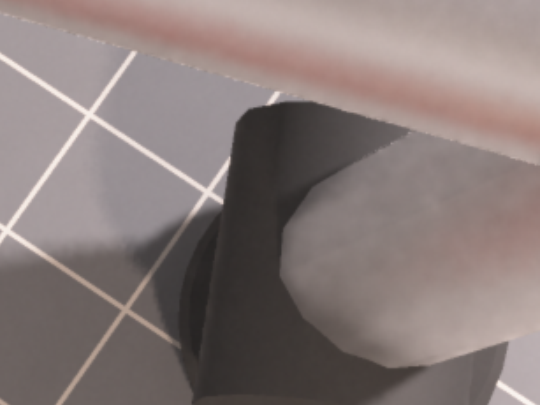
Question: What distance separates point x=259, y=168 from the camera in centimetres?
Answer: approx. 91.7cm

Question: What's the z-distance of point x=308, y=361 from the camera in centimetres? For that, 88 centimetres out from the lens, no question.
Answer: 88cm

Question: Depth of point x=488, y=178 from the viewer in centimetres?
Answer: approx. 73.6cm

